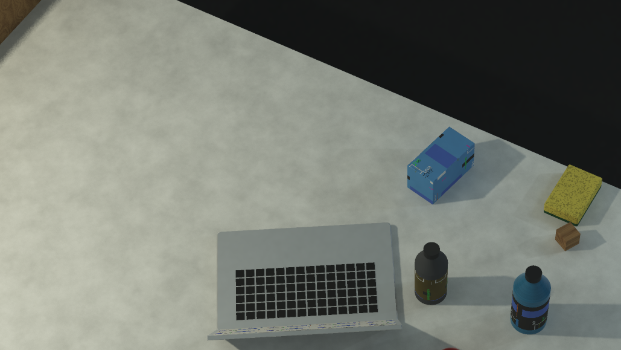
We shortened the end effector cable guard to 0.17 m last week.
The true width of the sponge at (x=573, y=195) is 0.08 m.
